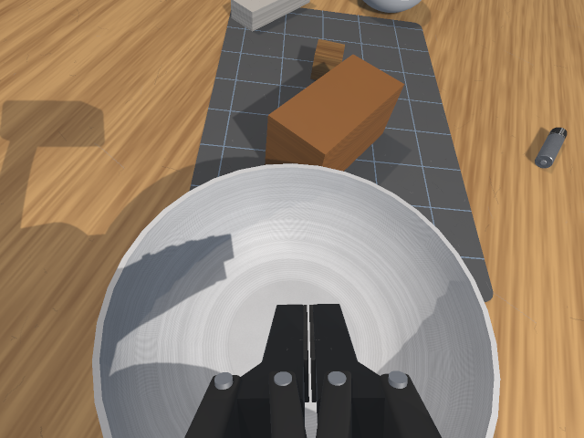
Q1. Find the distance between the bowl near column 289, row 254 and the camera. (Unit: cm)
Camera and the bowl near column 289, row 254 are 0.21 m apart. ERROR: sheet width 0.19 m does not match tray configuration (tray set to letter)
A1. 21

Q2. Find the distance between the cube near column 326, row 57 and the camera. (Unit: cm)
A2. 28.8

